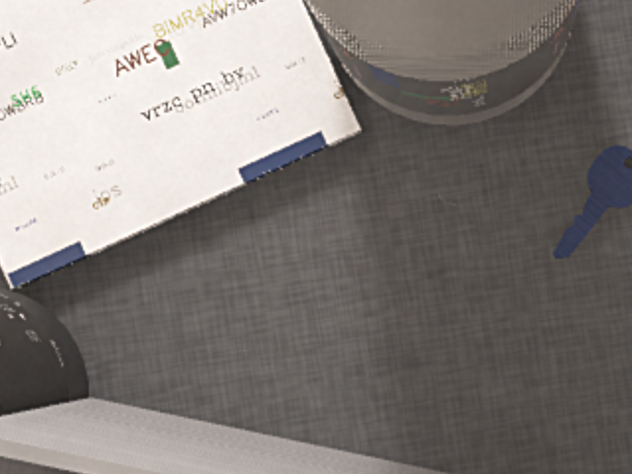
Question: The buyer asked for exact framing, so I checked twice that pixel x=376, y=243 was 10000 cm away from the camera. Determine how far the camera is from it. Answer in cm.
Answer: I think there's been a mix-up: it looks like 82.6 cm, not 10000 cm.

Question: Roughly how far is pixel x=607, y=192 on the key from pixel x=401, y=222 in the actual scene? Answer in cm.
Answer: 7.2 cm

